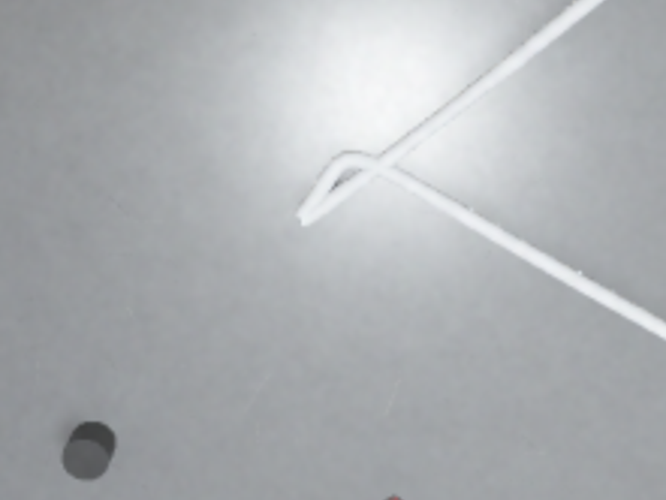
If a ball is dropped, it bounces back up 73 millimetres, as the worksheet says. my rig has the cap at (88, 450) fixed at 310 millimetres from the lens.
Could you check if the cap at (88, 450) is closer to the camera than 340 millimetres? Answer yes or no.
Yes
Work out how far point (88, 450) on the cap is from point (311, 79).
Straight line: 119 millimetres.
